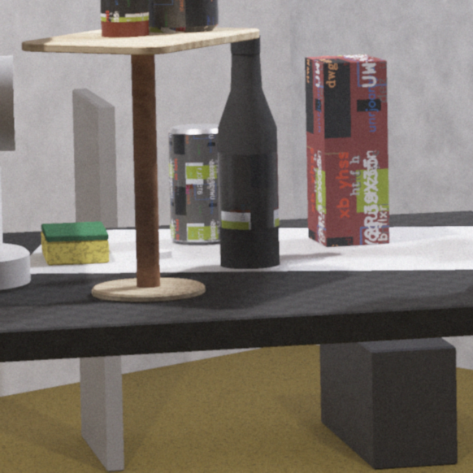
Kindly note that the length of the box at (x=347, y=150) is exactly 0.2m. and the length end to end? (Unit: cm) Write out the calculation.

Actual size ≈ 20.0 cm (your figure)
There's nothing to calculate: the length is 20.0 cm.
